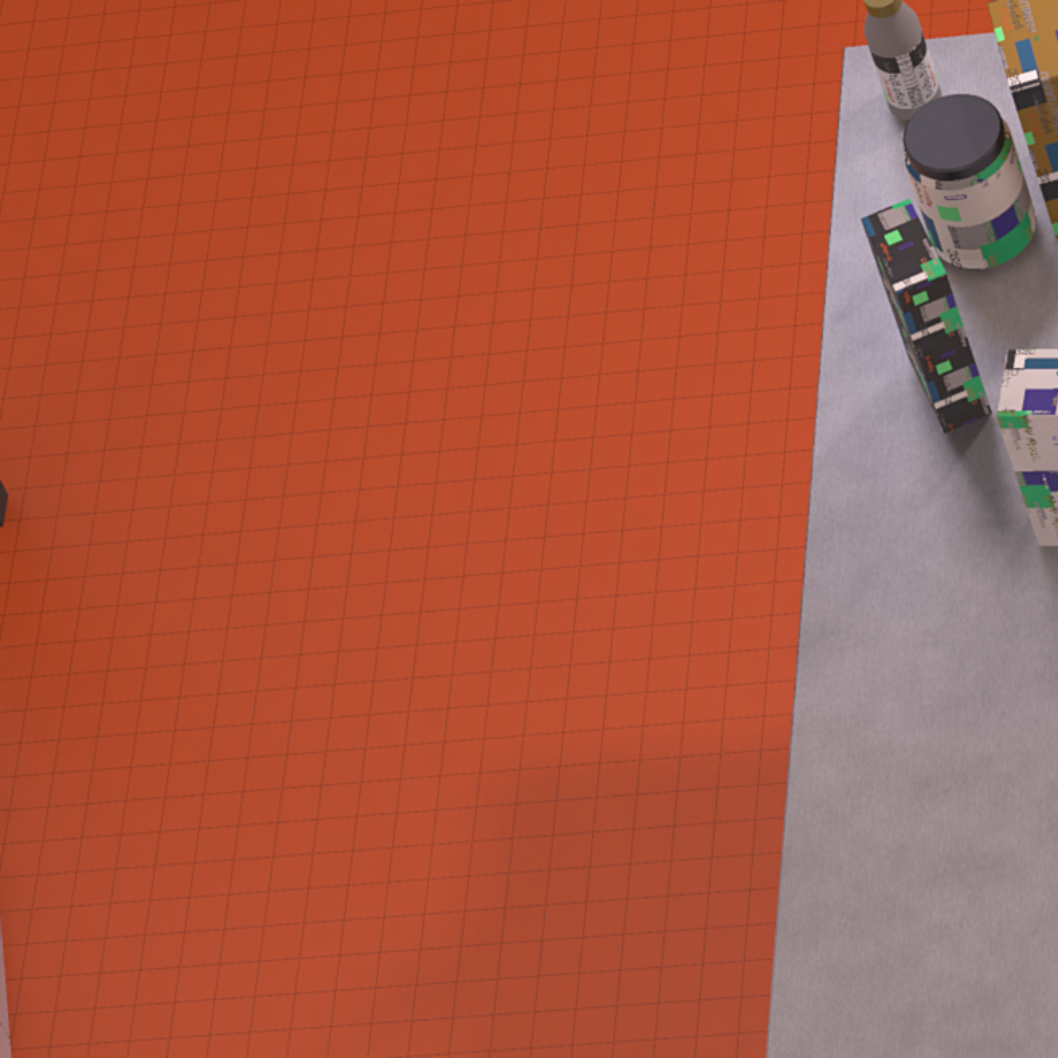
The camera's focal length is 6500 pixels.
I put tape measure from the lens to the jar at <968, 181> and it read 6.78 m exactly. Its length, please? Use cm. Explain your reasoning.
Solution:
Depth = 678.0 cm (given)
Edges: (940, 97), (996, 265)
Size in pixels = √((996 - 940)² + (265 - 97)²) = 177 px
Physical size = depth × size in pixels / focal length = 678.0 × 177 / 6500 = 18.5 cm
